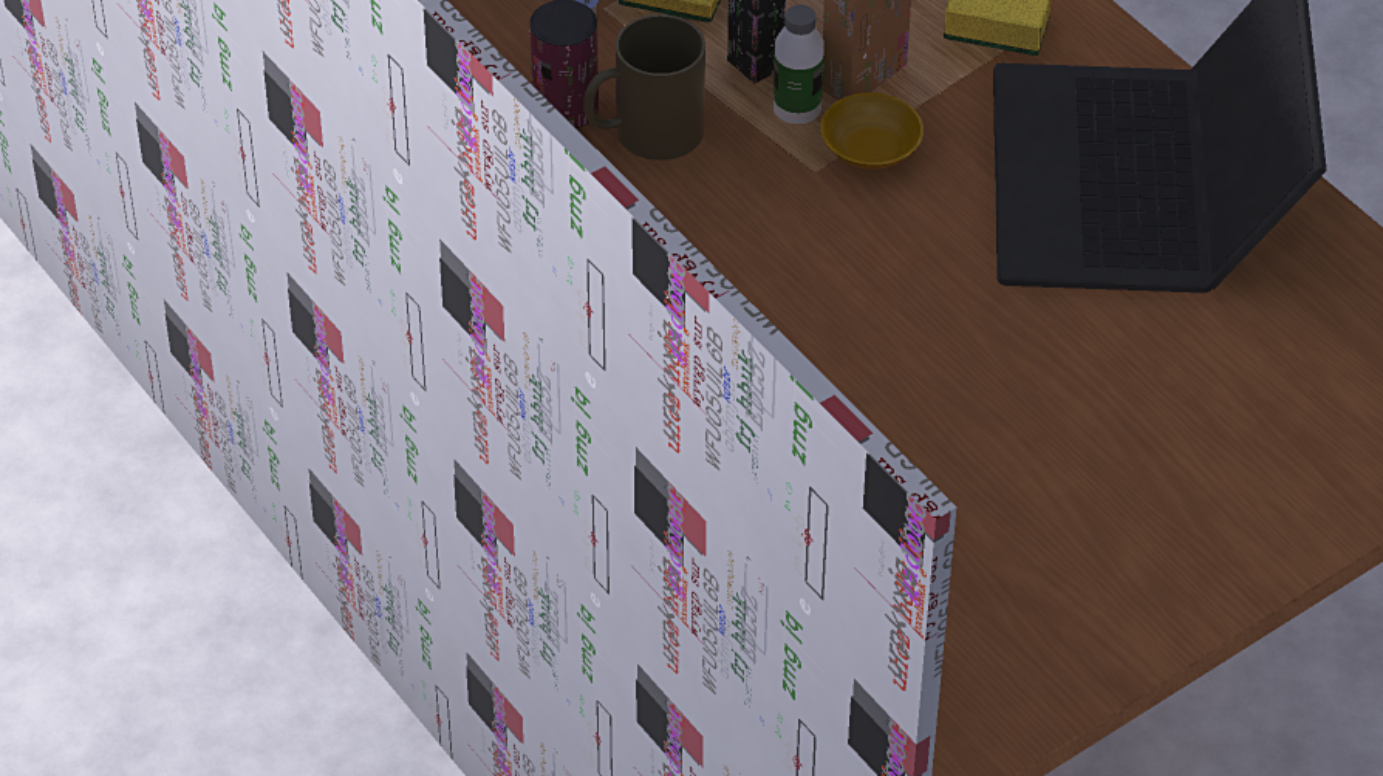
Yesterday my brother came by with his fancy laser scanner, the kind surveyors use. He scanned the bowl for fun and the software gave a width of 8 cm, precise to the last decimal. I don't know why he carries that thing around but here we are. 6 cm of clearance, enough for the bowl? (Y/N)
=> N
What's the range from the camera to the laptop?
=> Depth: 280 cm.
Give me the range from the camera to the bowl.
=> 282 cm.
